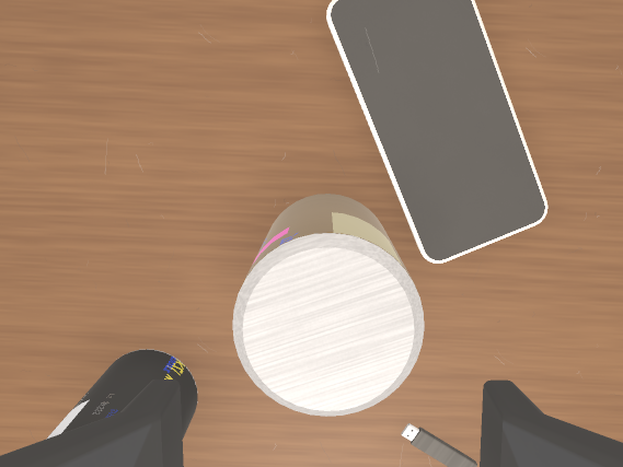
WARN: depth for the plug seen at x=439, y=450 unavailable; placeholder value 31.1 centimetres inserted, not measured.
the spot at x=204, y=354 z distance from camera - 33.8 centimetres
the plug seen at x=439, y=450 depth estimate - 34 centimetres
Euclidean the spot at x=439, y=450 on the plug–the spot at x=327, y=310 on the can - 17.8 centimetres
